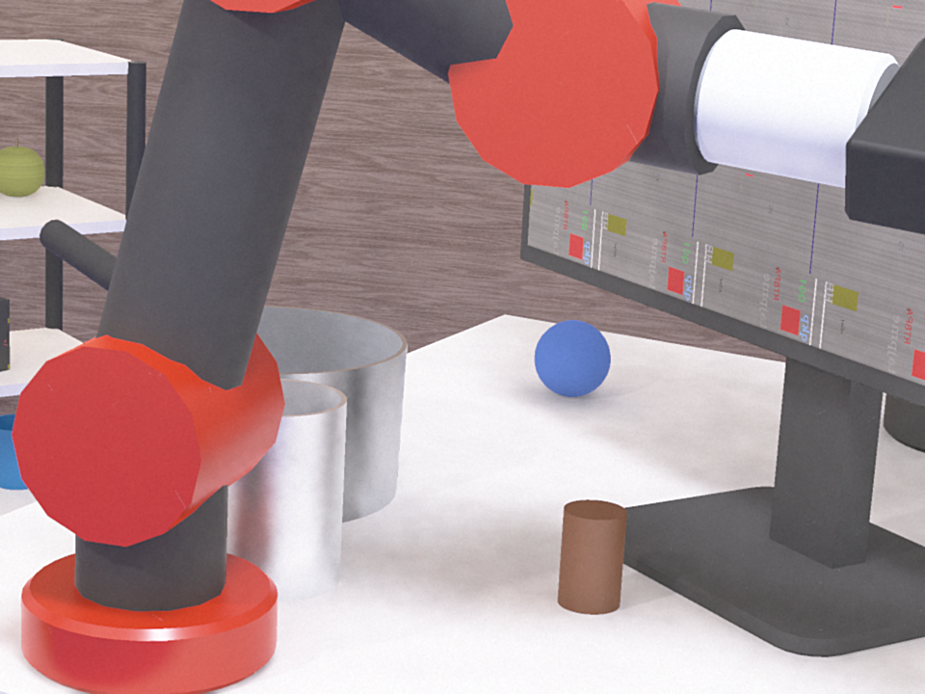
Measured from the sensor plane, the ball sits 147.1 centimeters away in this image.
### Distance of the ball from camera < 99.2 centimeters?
No

